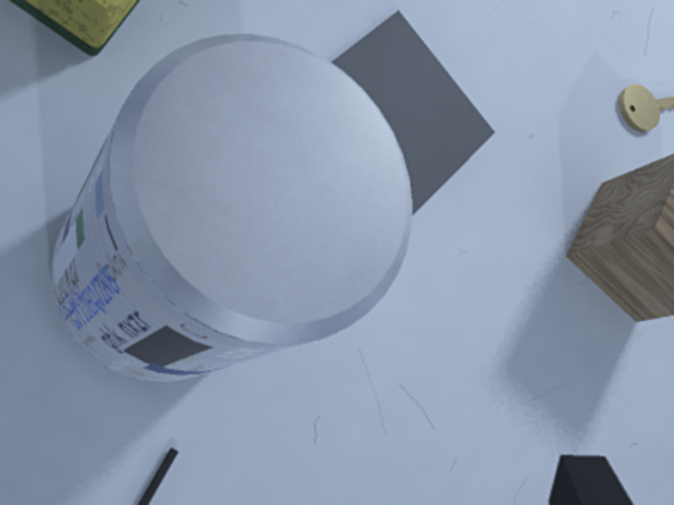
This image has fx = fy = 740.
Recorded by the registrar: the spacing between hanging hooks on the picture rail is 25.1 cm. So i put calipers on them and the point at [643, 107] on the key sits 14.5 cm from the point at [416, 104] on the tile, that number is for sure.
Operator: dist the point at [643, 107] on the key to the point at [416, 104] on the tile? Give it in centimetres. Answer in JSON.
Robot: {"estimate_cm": 14.5}
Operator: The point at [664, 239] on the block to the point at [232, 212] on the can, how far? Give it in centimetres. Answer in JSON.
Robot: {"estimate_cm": 22}
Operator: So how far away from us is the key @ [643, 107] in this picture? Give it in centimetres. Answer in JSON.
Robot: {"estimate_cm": 39.8}
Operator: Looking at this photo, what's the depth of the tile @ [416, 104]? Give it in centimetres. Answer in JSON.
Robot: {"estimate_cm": 32.9}
